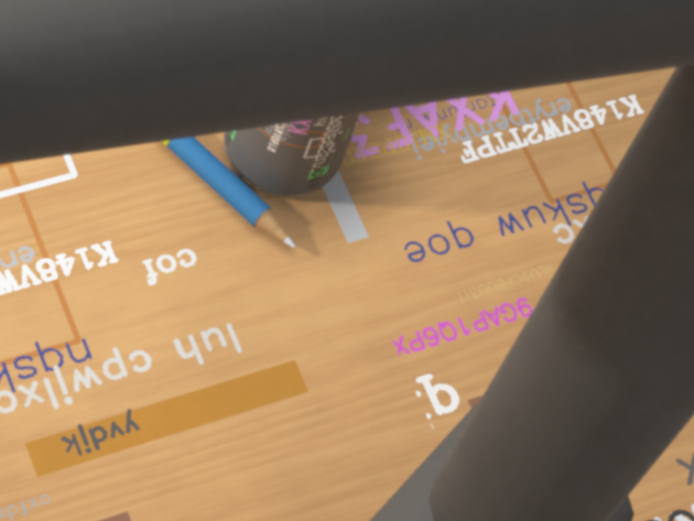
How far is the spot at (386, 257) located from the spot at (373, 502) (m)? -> 0.14 metres.
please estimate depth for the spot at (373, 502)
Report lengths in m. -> 1.048 metres.
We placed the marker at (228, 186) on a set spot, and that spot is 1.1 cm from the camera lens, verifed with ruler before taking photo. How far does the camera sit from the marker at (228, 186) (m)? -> It looks closer to 1.099 metres, so I'd double-check that 1.1 cm.
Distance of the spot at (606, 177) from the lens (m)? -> 1.166 metres.
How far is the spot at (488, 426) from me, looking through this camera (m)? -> 0.767 metres.
